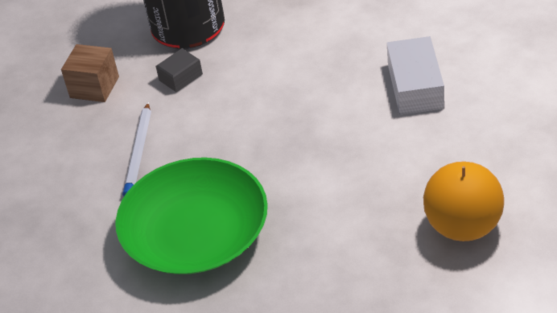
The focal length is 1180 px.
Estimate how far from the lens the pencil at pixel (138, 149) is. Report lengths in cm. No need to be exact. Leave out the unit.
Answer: 110
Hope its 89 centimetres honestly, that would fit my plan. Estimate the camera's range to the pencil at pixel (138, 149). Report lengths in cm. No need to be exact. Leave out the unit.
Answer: 110
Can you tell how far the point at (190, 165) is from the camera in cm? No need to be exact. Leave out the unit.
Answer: 106
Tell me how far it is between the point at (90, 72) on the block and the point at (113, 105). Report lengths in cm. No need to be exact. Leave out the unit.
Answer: 4
